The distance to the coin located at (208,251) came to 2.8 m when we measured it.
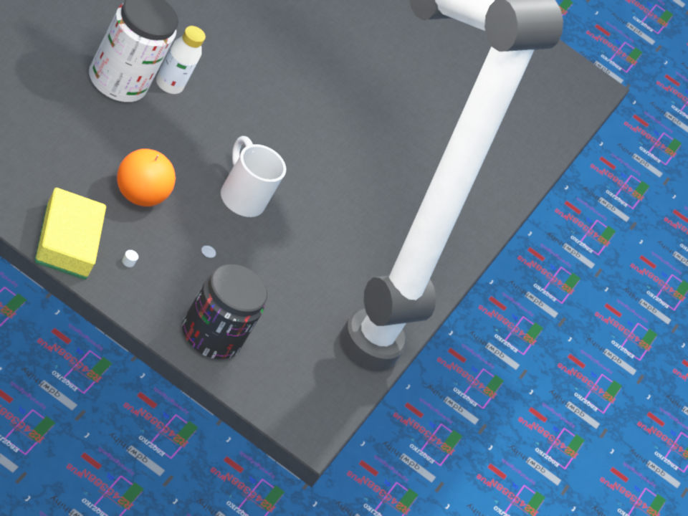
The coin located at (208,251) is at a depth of 2.8 m.
